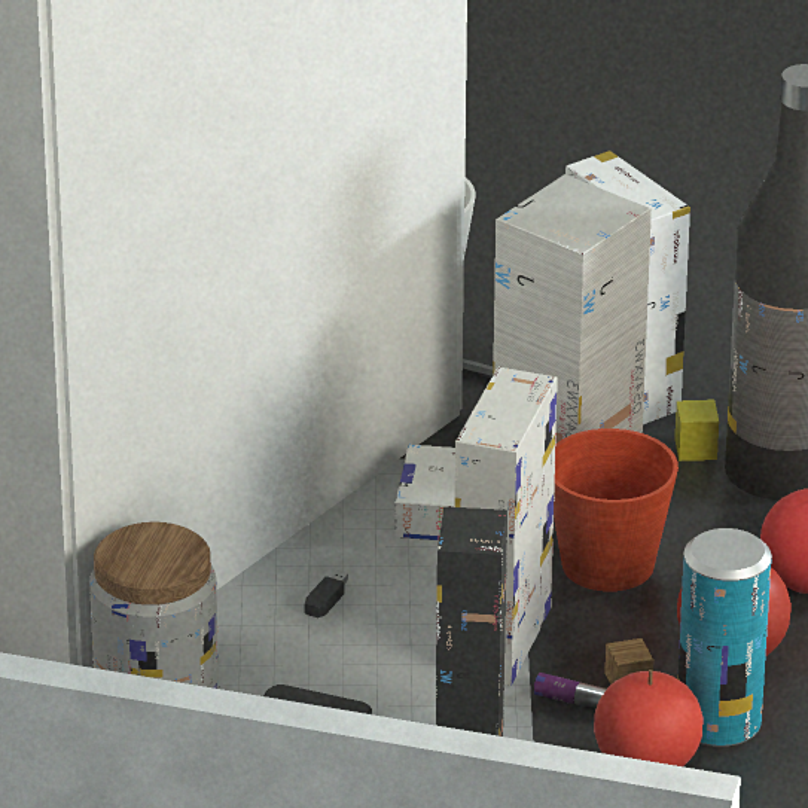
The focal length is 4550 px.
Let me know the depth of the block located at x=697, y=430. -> Maybe 3.06 metres.
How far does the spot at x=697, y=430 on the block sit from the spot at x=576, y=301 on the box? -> 0.16 metres or so.
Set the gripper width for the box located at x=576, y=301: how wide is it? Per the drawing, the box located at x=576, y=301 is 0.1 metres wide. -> 0.1 metres wide.
